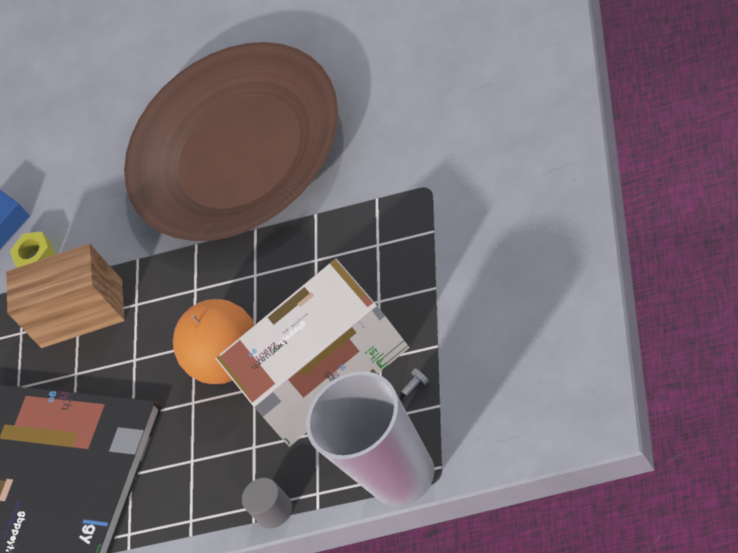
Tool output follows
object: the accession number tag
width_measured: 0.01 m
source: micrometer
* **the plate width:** 0.19 m
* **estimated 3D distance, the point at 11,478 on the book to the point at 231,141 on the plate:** 0.34 m
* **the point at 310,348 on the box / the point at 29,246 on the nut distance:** 0.36 m
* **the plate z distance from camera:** 2.51 m
